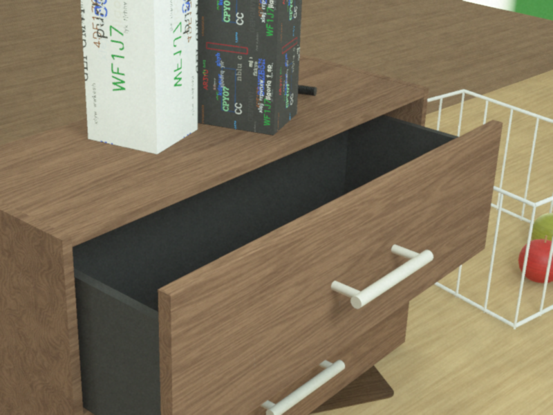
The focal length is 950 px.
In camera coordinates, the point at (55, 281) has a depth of 69.1 centimetres.
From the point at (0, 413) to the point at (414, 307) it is 58.9 centimetres.
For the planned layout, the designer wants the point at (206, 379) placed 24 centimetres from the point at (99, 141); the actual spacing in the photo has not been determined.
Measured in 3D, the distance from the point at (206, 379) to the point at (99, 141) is 26.2 centimetres.
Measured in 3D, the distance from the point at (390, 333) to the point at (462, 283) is 23.1 centimetres.
